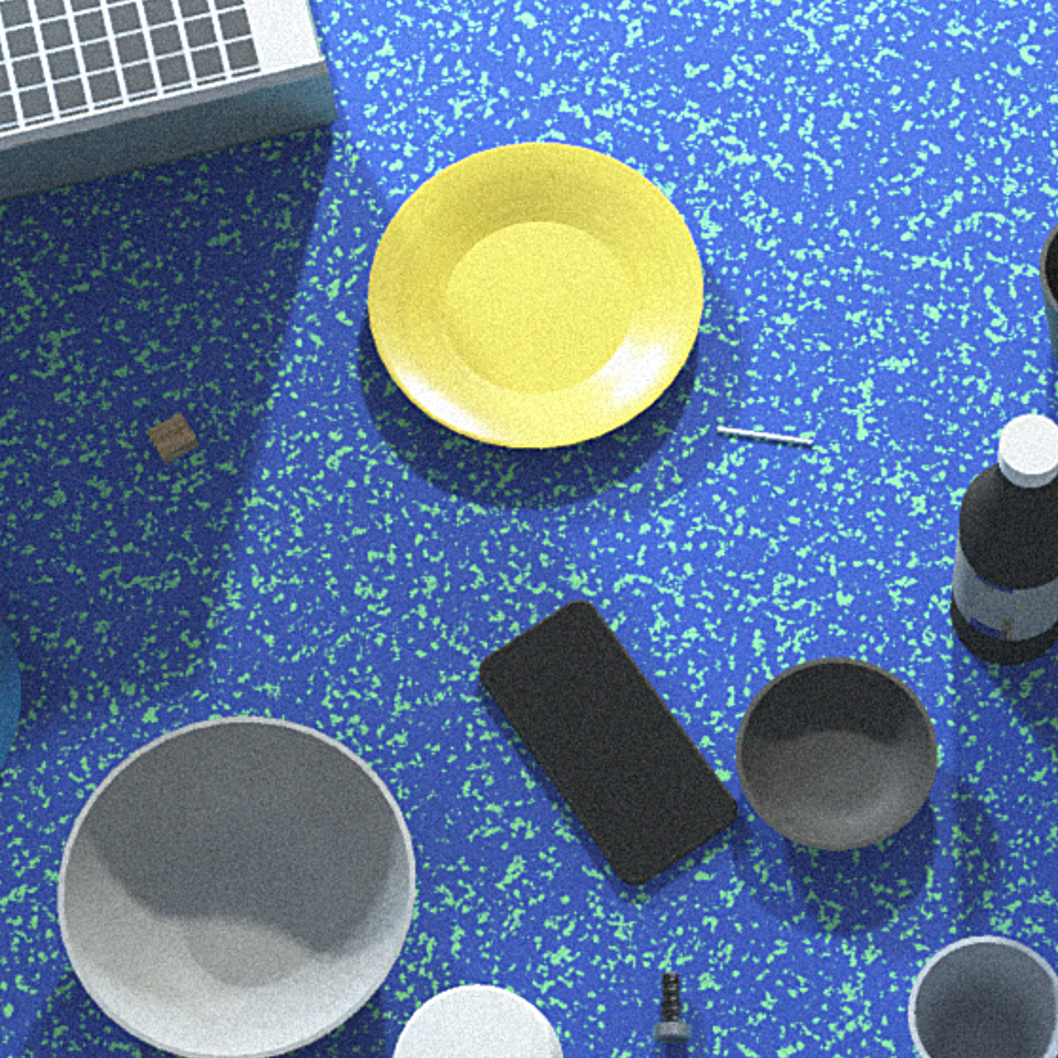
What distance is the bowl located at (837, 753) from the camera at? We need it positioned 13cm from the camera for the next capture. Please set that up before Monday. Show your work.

True size ≈ 10.1 cm
Edge pixels: (736, 753), (935, 753)
Apparent size = 935 − 736 = 199 px
Focal length ≈ 3930 px
Depth = focal length × true size ÷ apparent size = 3930 × 10.1 ÷ 199 = 199.5 cm
